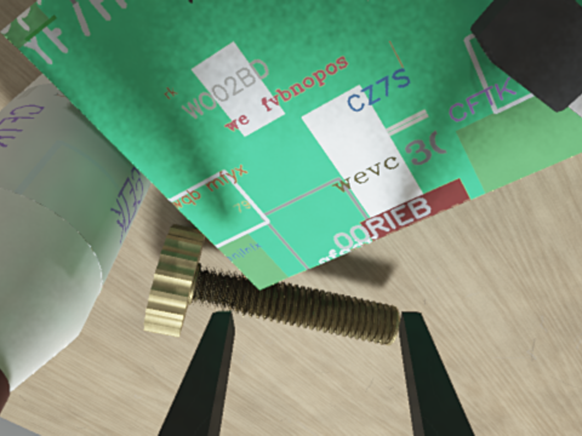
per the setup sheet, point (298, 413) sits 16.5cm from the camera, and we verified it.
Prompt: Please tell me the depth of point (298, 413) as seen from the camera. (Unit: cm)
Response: 16.5cm.

